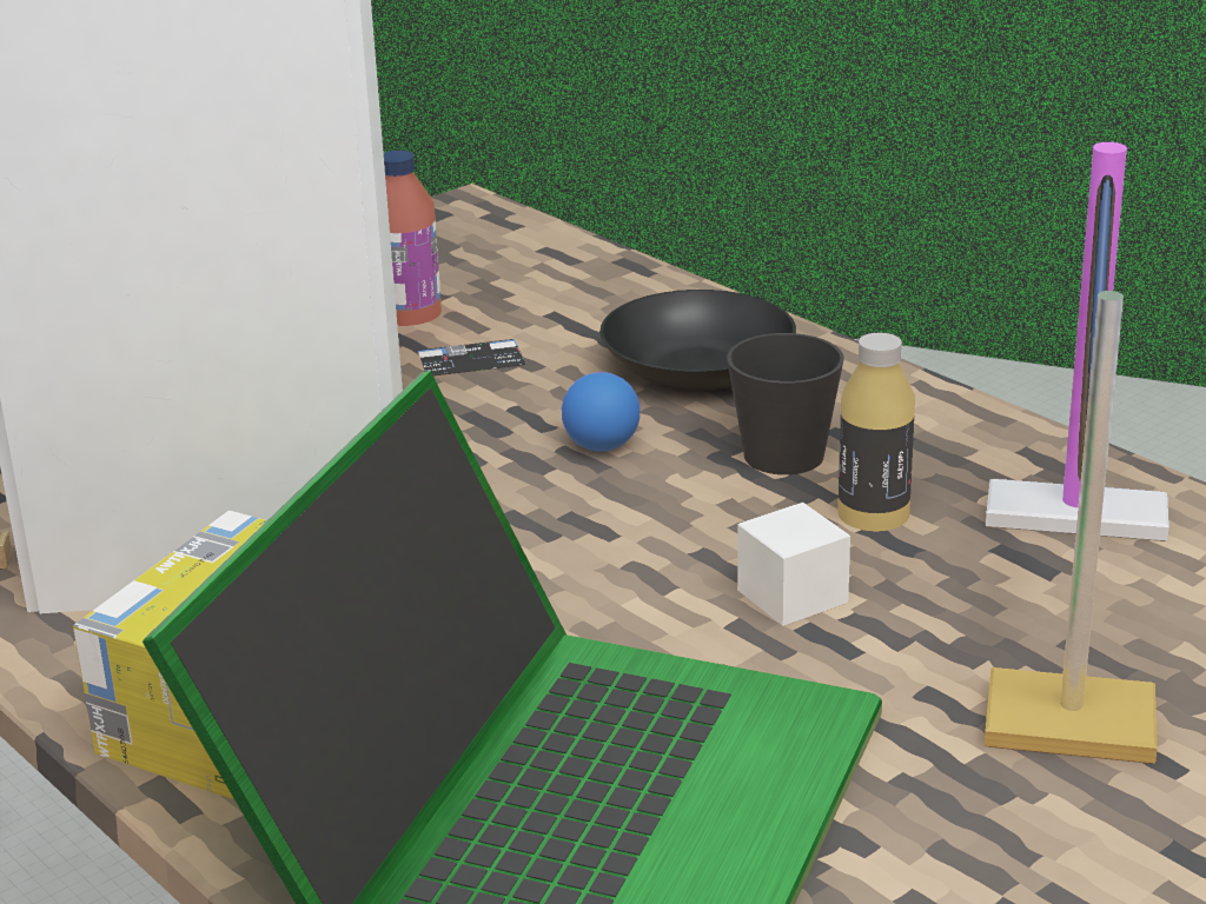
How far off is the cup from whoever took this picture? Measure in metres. 1.56 meters
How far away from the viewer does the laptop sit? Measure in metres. 1.28 meters
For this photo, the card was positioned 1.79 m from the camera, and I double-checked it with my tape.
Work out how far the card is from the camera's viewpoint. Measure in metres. 1.79 meters
